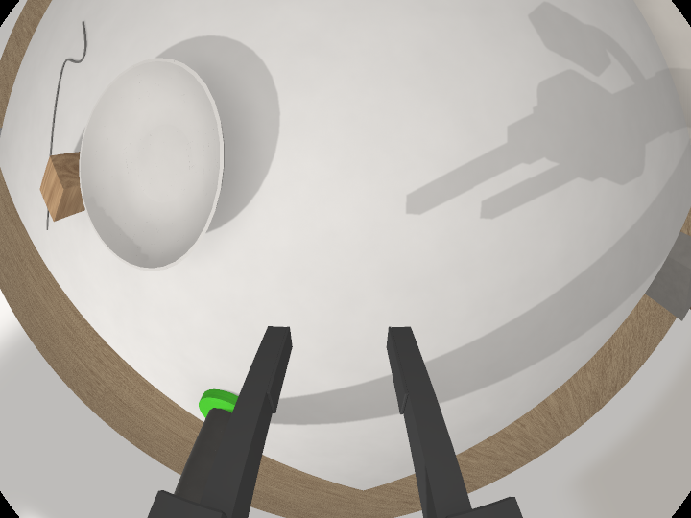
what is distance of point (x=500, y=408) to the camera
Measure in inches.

12.6 inches

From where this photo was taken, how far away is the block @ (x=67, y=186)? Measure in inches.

6 inches

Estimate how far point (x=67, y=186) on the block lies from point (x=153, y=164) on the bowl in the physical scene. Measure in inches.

4.6 inches

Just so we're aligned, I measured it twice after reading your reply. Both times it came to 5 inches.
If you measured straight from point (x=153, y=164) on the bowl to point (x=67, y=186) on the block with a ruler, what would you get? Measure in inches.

5 inches

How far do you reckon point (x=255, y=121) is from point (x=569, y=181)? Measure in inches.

13.5 inches

